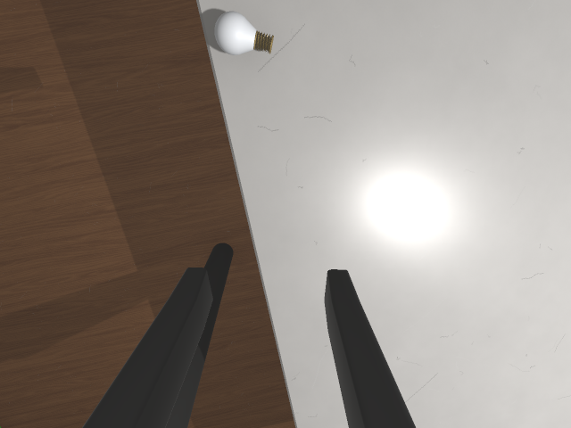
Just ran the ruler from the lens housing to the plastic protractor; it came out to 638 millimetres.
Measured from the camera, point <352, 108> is 220 millimetres away.
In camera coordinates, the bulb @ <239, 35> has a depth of 181 millimetres.
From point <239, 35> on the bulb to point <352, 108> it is 98 millimetres.
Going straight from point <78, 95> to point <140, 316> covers 923 millimetres.
